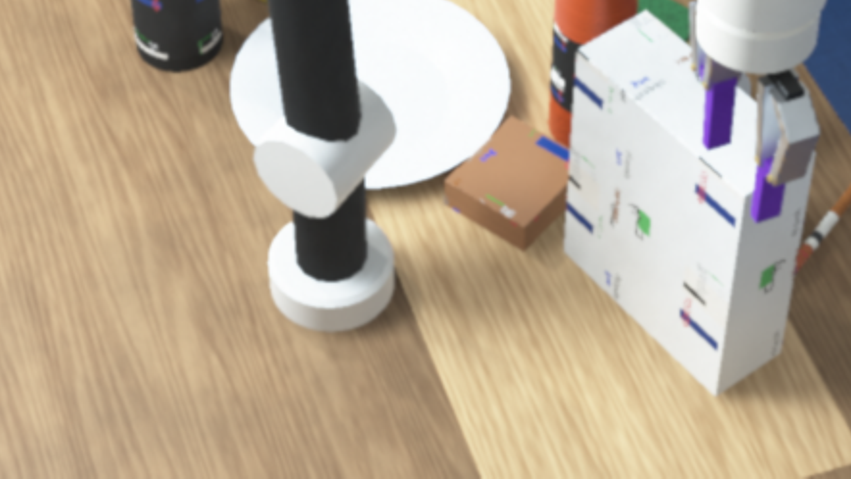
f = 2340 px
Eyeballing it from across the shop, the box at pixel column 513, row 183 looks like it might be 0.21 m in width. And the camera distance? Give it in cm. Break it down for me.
Physical size ≈ 7.7 cm
Edge pixels: (473, 156), (564, 210)
Size in the image = √((564 - 473)² + (210 - 156)²) = 106 px
Depth = focal length · physical size / size in the image = 2340 · 7.7 / 106 = 170.0 cm
